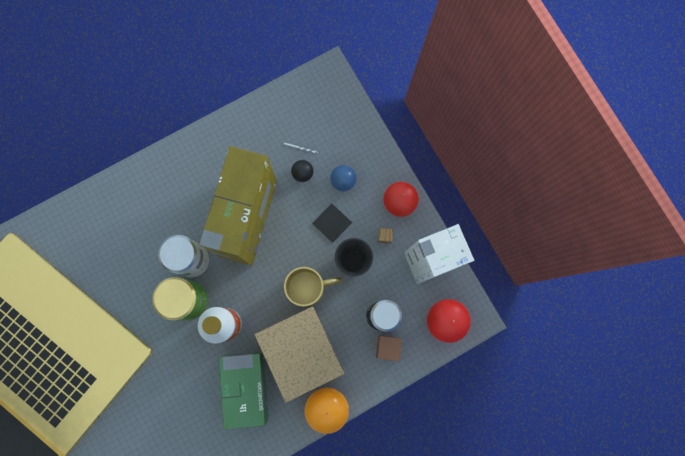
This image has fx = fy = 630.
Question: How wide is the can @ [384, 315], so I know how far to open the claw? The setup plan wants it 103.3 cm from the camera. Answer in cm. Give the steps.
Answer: Depth: about 105.8 cm
Endpoints: (366, 315), (401, 315)
Span in the image = 401 - 366 = 35 px
Actual span = depth * span in the image / focal length = 105.8 * 35 / 630 = 5.9 cm
